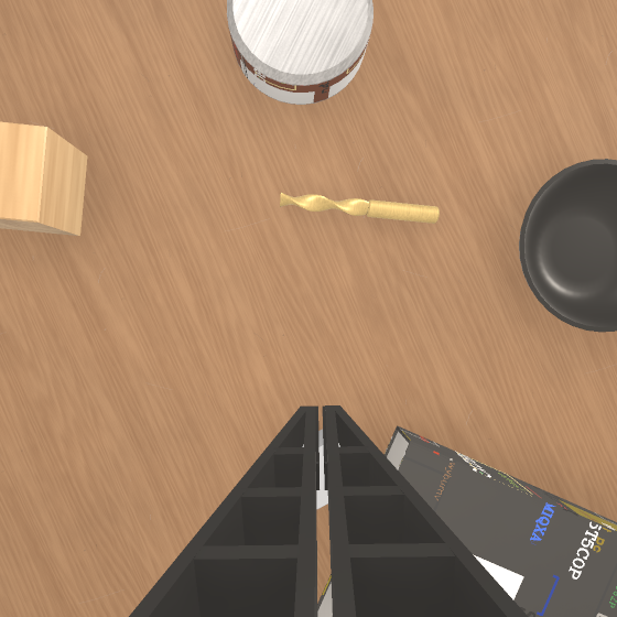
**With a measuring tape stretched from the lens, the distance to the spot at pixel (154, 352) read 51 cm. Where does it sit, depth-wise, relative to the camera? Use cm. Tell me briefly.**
51 cm, as you mentioned.

